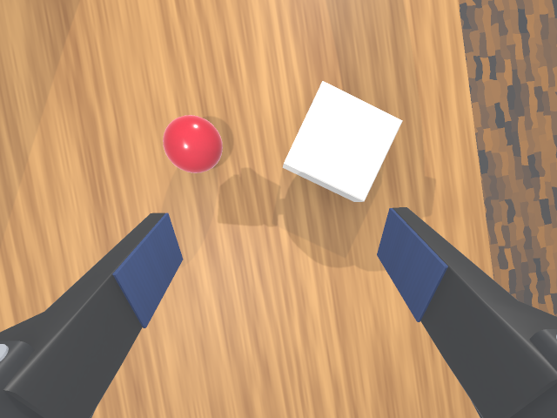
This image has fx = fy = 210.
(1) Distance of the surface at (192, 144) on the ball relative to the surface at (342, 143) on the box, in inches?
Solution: 4.1
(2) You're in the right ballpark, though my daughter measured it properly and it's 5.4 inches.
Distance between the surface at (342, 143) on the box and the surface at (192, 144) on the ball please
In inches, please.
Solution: 5.4
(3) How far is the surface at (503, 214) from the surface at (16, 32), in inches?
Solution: 73.7
